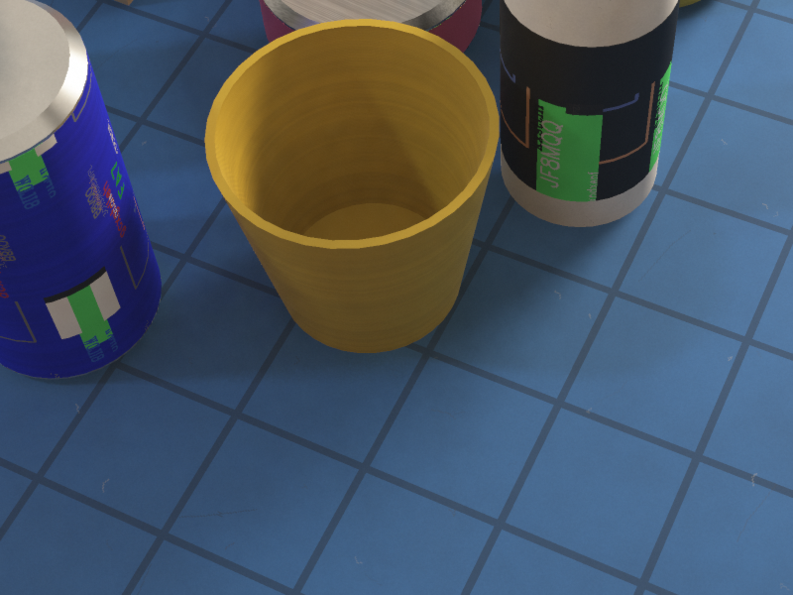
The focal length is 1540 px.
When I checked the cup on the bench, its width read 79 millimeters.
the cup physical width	79 millimeters
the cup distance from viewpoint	493 millimeters
